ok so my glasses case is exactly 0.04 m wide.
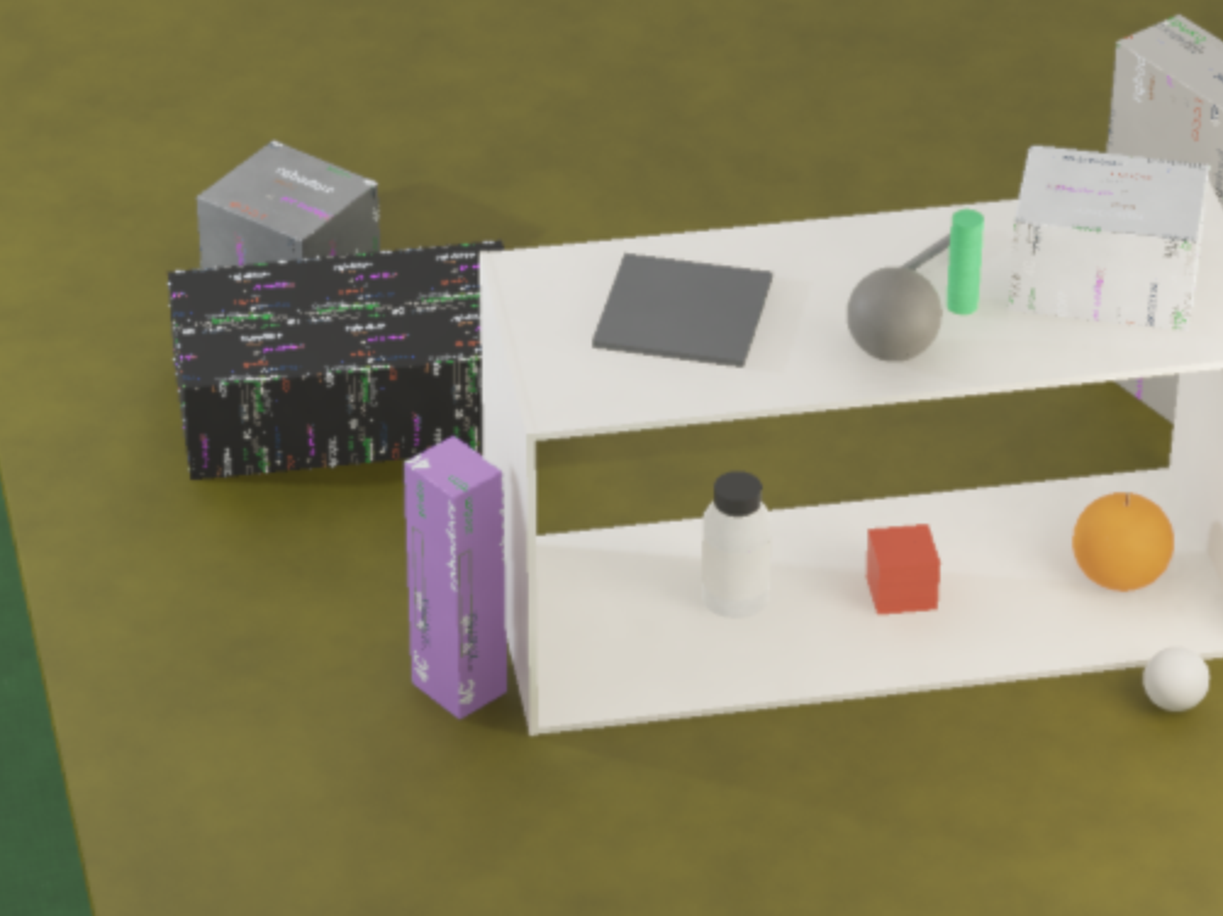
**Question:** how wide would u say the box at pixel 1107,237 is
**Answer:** The span of the box at pixel 1107,237 from edge to edge is 0.11 m.

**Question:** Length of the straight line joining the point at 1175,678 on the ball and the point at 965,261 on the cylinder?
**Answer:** In the real scene, the point at 1175,678 on the ball and the point at 965,261 on the cylinder are separated by 0.29 m, point to point.

